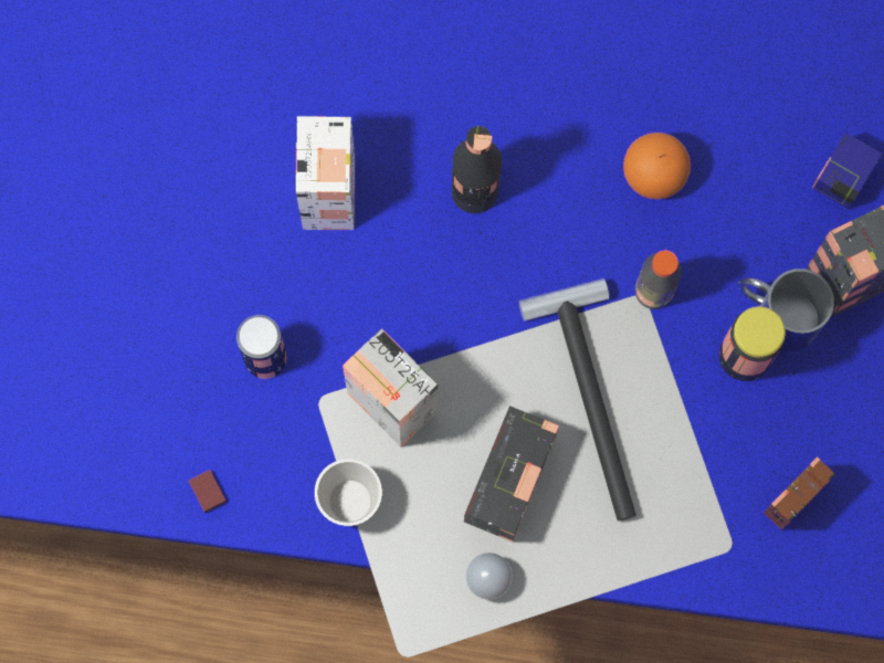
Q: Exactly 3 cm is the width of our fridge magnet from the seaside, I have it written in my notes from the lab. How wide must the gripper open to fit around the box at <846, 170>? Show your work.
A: Distance from the camera ≈ 307.1 cm
Edge pixels: (828, 159), (865, 181)
Size in pixels = sqrt((865 - 828)^2 + (181 - 159)^2) = 43 px
Focal length ≈ 2450 px
Real size = distance from the camera * size in pixels / focal length = 307.1 * 43 / 2450 = 5.4 cm
